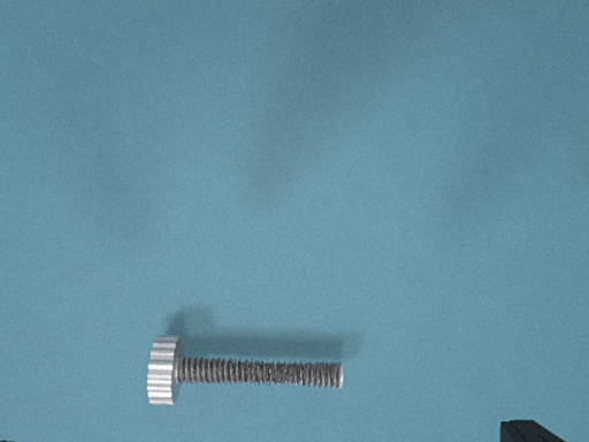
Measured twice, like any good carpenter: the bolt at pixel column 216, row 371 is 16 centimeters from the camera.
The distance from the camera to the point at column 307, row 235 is 16.8 centimeters.
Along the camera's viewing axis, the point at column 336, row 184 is 16.6 centimeters out.
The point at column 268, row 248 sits 16.8 centimeters from the camera.
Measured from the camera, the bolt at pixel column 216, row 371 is 16 centimeters away.
